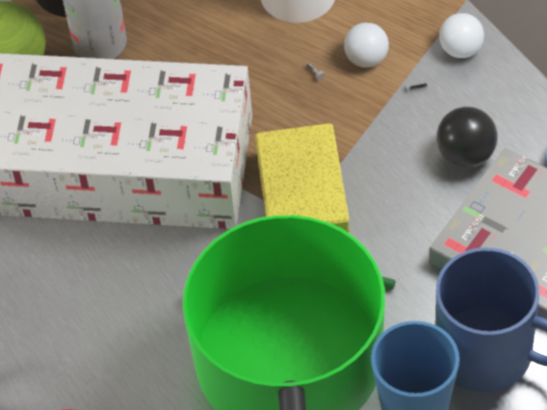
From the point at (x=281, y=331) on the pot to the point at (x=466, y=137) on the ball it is 25 cm.
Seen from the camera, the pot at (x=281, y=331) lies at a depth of 175 cm.
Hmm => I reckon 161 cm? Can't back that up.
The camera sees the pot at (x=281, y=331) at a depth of 175 cm.
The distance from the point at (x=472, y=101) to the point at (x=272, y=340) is 32 cm.
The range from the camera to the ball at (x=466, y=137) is 181 cm.
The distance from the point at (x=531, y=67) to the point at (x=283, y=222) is 34 cm.
